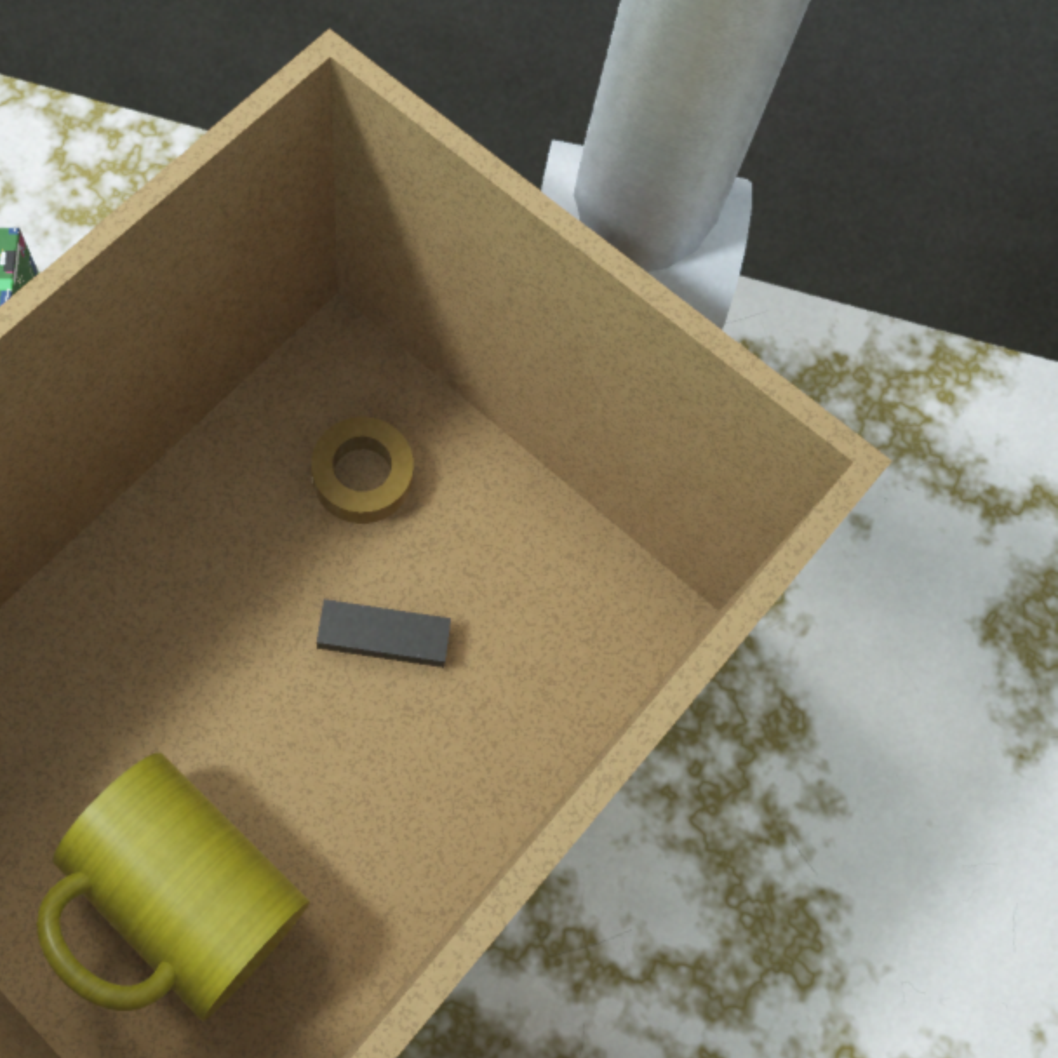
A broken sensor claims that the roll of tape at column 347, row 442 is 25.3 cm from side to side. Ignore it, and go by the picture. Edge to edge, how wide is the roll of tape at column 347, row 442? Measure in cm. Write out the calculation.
Distance from the camera ~ 73.5 cm
Edge pixels: (312, 470), (411, 470)
Size in the image = 411 - 312 = 99 px
Focal length ~ 1370 px
Real size = distance from the camera * size in the image / focal length = 73.5 * 99 / 1370 = 5.3 cm
